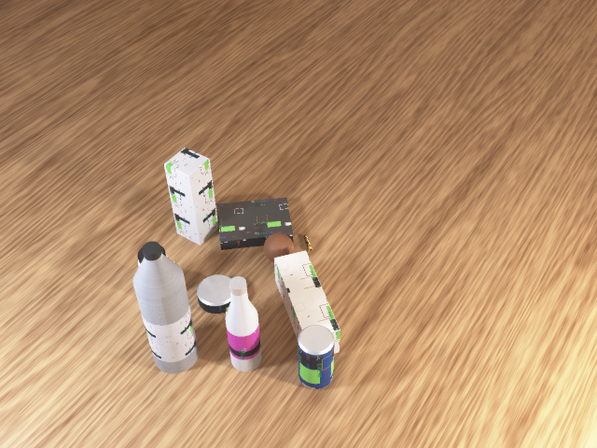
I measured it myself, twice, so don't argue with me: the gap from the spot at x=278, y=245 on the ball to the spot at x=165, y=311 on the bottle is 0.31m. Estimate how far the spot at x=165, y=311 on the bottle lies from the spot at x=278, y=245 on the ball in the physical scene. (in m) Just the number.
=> 0.31
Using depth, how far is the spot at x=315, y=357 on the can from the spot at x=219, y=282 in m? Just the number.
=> 0.28
